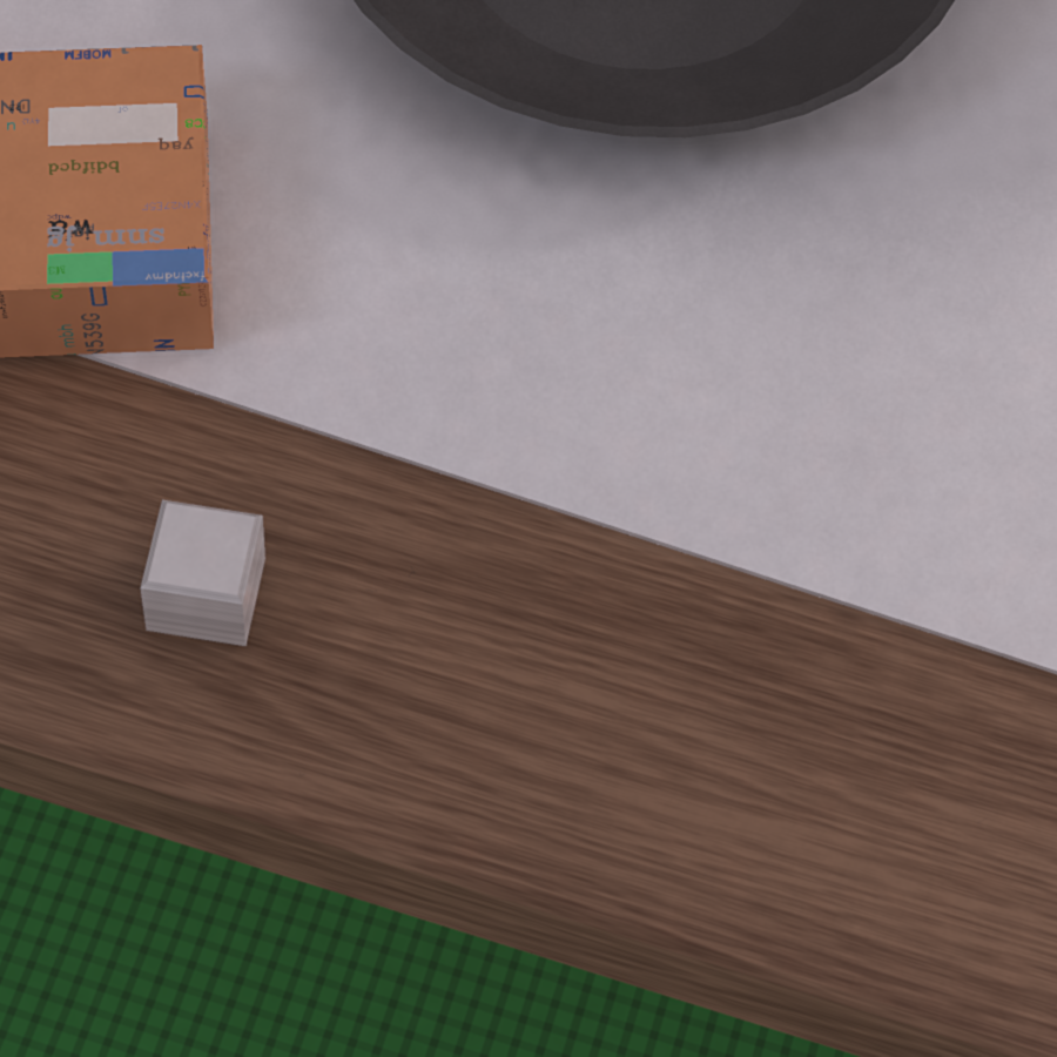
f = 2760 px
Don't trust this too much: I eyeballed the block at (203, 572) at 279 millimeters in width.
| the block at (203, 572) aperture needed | 23 millimeters |
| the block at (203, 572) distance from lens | 570 millimeters |
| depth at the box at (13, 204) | 606 millimeters |
